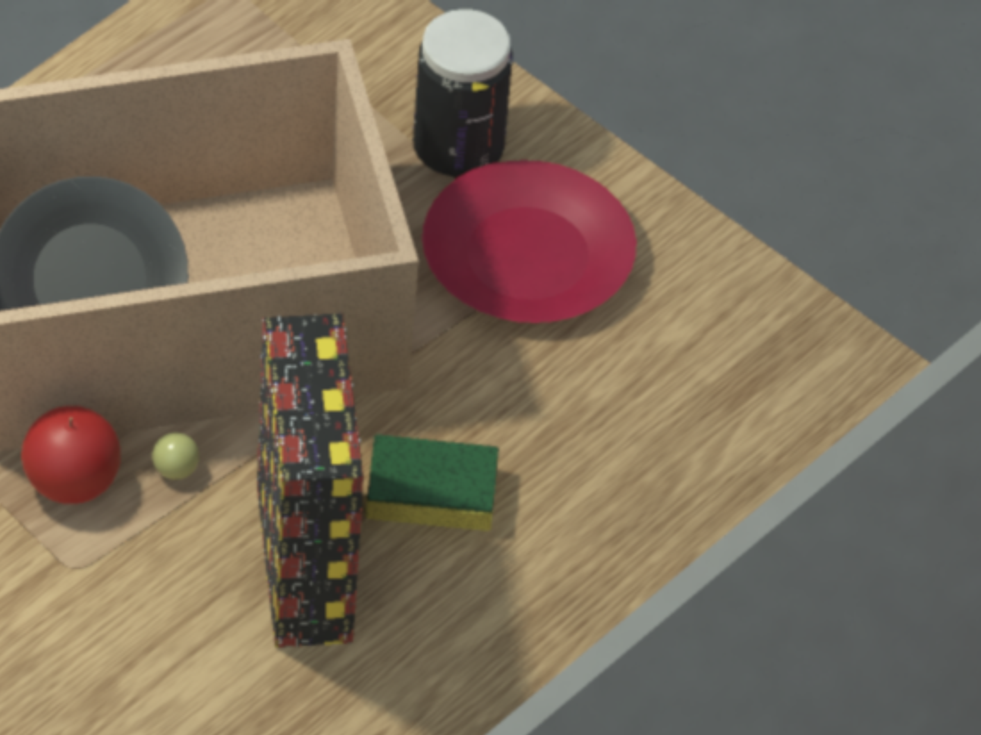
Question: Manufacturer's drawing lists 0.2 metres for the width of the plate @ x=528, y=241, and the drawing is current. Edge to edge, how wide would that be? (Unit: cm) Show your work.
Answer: Physical size = 20.0 cm (your figure)
Answer: 20.0 cm
